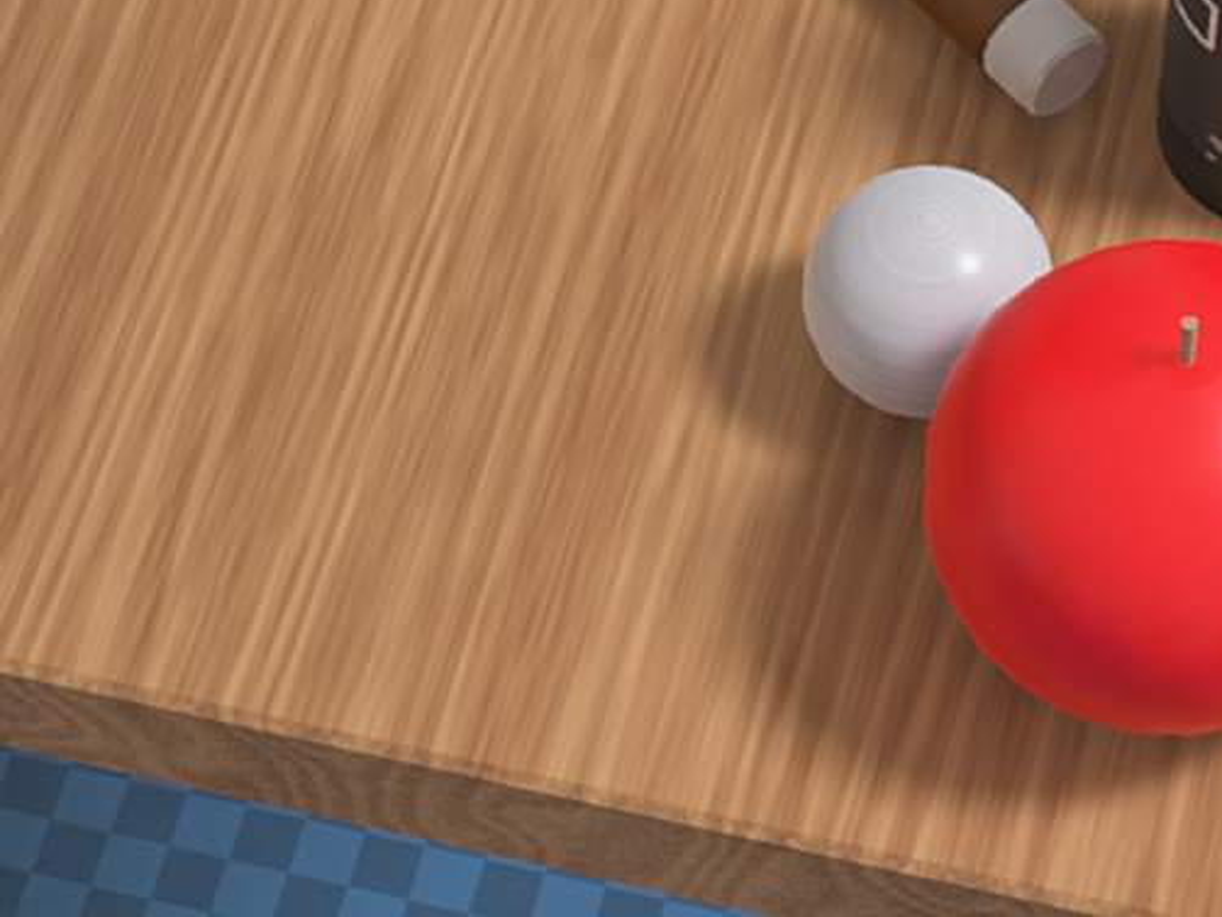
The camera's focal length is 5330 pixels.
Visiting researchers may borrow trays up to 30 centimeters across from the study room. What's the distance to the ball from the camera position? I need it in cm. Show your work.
True span ≈ 4.1 cm
Endpoints: (833, 372), (988, 181)
Span in the image = √((988 - 833)² + (372 - 181)²) = 246 px
Depth = focal length × true span / span in the image = 5330 × 4.1 / 246 = 88.8 cm
